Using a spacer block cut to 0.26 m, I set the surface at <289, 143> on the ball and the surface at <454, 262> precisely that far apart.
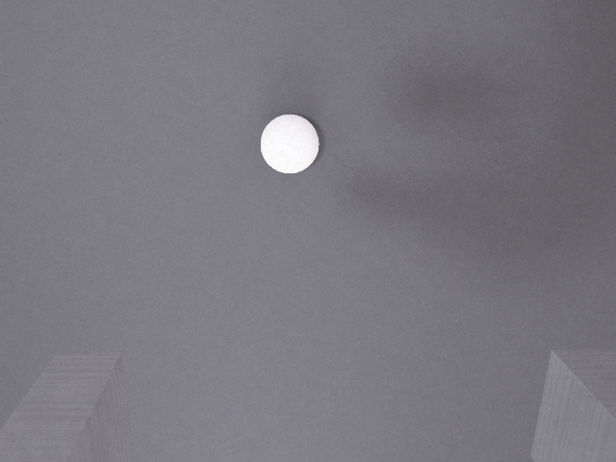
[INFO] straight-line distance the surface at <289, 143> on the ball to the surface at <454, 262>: 0.26 m
